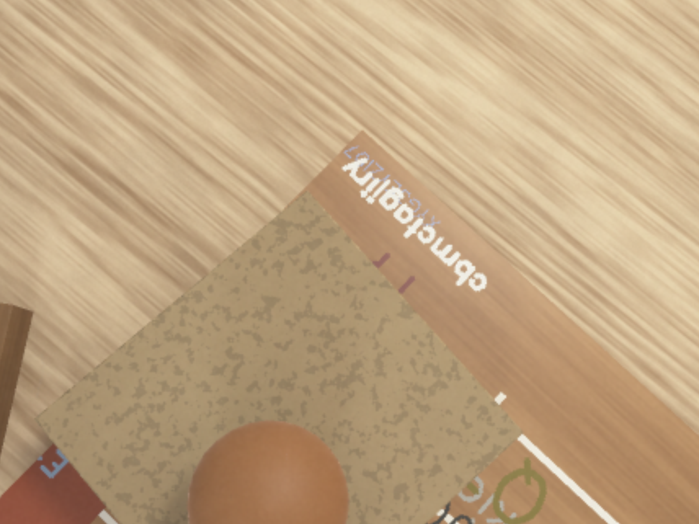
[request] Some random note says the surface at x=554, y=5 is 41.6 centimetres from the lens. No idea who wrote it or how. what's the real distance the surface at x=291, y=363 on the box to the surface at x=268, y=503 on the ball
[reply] 6.9 centimetres
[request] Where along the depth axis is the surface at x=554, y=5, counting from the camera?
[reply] 34.5 centimetres
